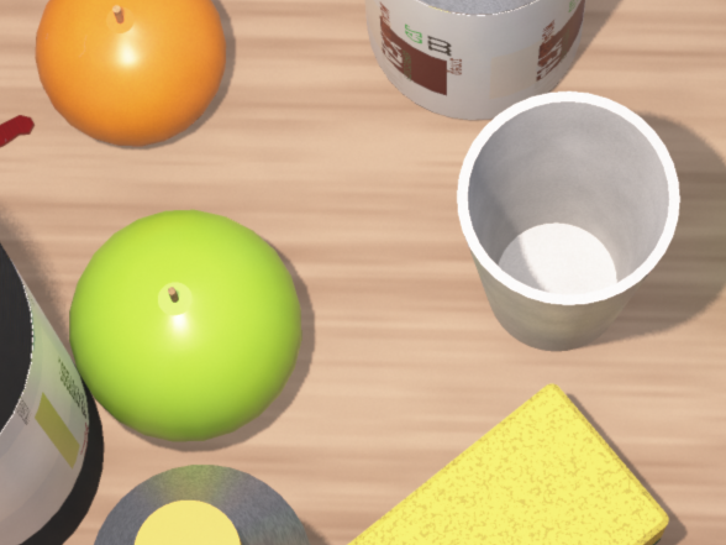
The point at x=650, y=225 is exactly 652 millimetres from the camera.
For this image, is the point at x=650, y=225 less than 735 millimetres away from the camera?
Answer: yes
